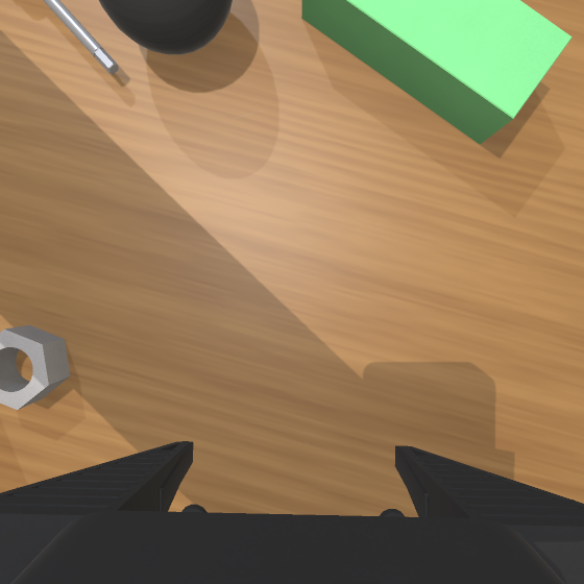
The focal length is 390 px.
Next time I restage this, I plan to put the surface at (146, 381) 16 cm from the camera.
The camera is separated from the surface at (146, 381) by 19.3 cm.
